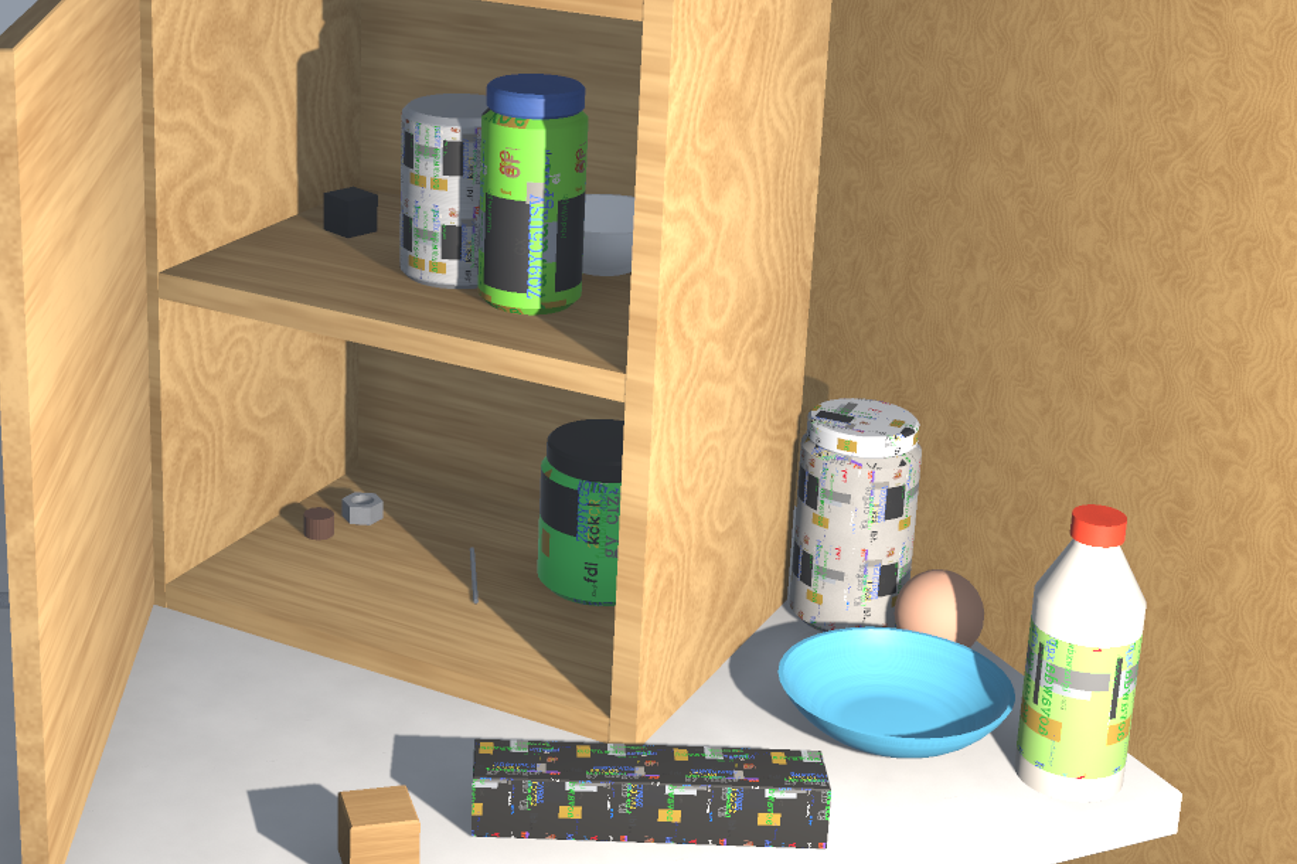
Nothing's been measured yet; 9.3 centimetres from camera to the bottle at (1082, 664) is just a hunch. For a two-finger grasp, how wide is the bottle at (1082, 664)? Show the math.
Distance from the camera ≈ 123.6 cm
Edges: (1028, 646), (1138, 659)
Size in pixels = √((1138 - 1028)² + (659 - 646)²) = 111 px
Focal length ≈ 2180 px
Real size = distance from the camera · size in pixels / focal length = 123.6 · 111 / 2180 = 6.3 cm
